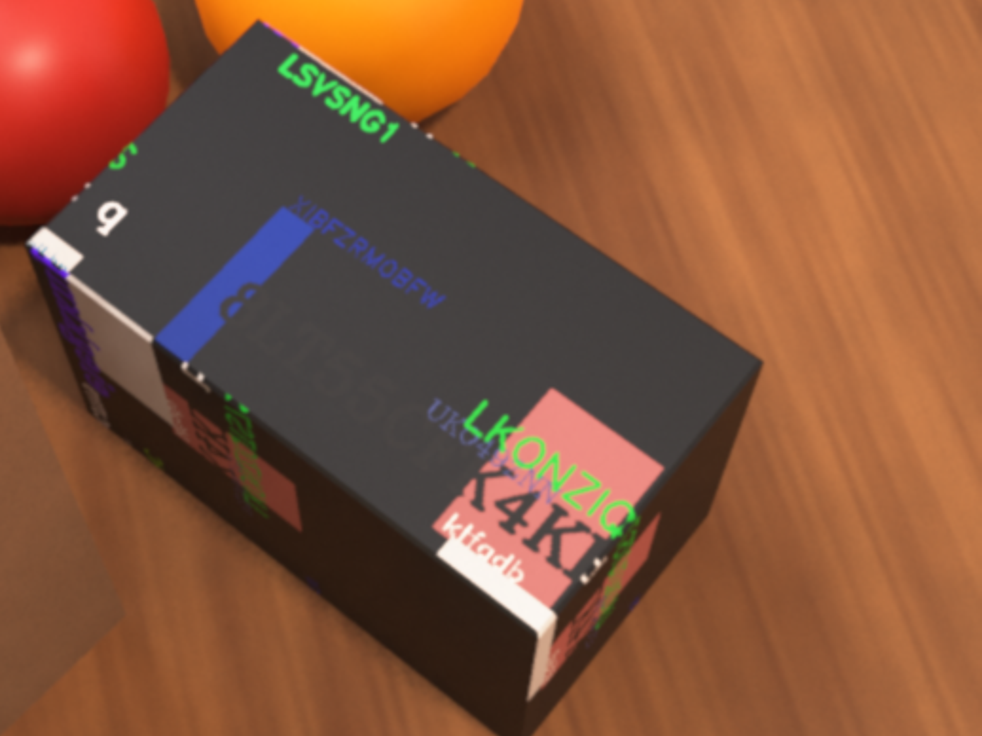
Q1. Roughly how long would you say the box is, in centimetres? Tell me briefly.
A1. Around 13.5 centimeters long.

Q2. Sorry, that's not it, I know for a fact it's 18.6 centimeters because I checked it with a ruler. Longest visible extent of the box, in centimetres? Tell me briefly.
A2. 18.6 centimeters end to end.

